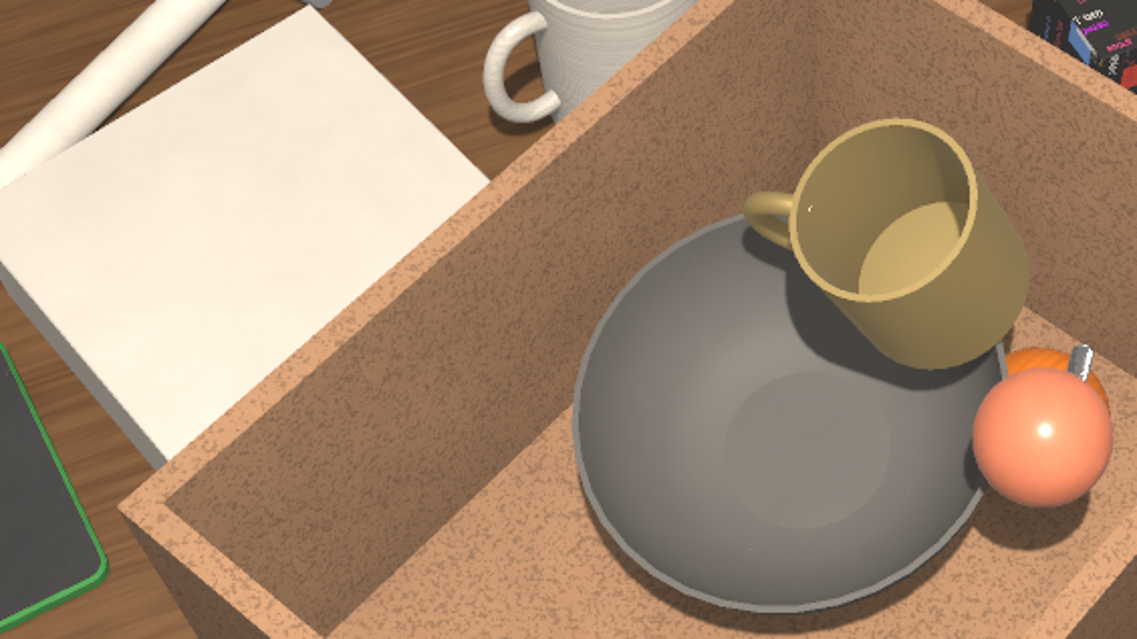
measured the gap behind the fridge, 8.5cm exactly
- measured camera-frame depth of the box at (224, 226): 92.3cm.
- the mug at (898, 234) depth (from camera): 88cm.
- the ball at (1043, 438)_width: 5.5cm.
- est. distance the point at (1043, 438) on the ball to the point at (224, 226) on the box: 40.3cm.
